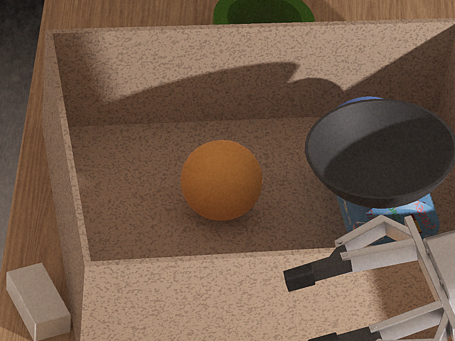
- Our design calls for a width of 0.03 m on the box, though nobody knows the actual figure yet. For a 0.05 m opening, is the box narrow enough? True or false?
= true
